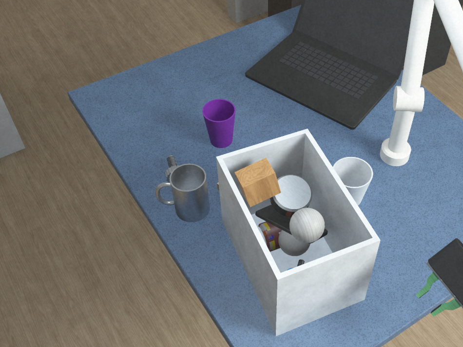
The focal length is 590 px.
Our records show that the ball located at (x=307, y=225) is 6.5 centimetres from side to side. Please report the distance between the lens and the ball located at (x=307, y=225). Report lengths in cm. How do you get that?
Real size ≈ 6.5 cm (from the question)
Opposite edges: (289, 225), (324, 225)
Apparent size = 324 - 289 = 35 px
Distance from the camera = focal length · real size / apparent size = 590 · 6.5 / 35 = 109.6 cm
